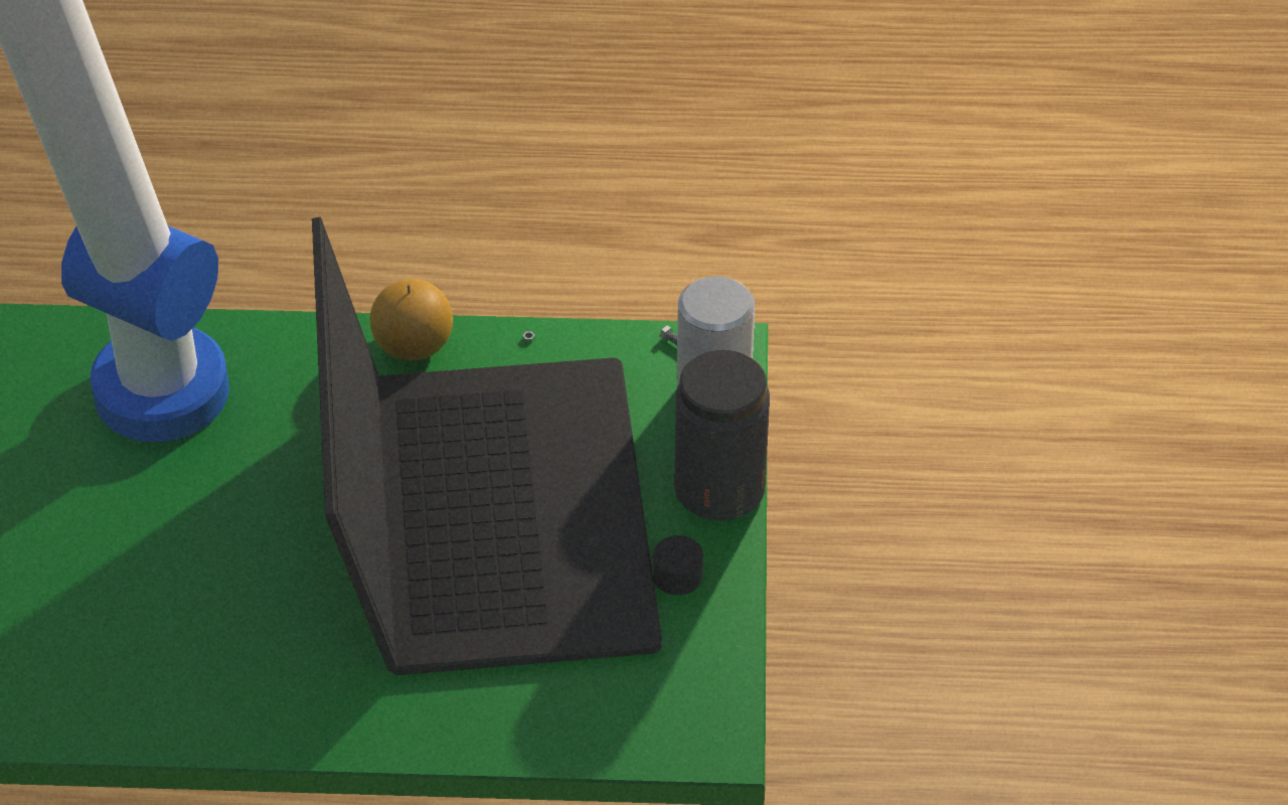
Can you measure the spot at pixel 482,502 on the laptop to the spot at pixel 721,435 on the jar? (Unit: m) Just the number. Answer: 0.2
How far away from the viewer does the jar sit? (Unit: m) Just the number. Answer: 2.4
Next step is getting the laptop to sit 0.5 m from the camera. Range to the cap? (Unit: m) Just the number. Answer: 2.4
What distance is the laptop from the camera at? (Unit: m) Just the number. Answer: 2.5
